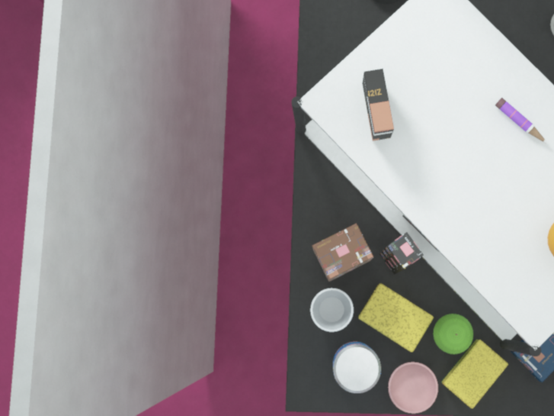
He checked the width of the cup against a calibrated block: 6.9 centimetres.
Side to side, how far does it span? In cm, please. 6.9 centimetres.
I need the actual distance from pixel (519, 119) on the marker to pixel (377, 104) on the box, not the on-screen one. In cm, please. About 21.9 centimetres.
